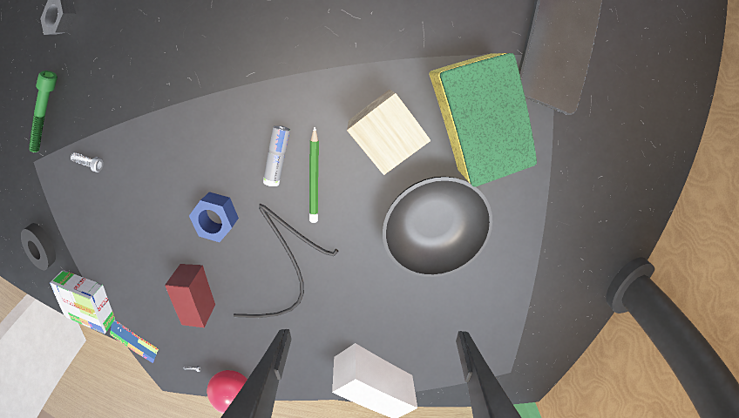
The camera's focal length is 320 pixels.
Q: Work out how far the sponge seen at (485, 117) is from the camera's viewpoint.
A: Its depth is about 217 mm.
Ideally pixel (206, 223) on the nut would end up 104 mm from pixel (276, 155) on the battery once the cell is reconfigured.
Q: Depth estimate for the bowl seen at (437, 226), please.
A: 296 mm, roughly.
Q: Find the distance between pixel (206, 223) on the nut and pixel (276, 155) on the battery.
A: The distance is about 103 mm.
